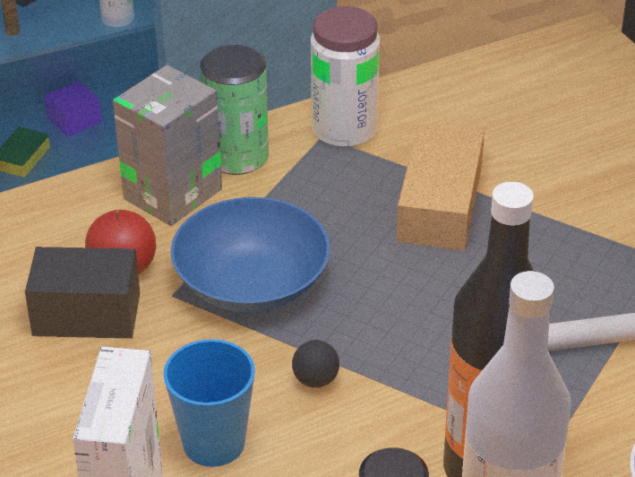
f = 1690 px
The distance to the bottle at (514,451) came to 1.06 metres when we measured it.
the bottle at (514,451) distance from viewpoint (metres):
1.06
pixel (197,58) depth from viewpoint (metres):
2.15
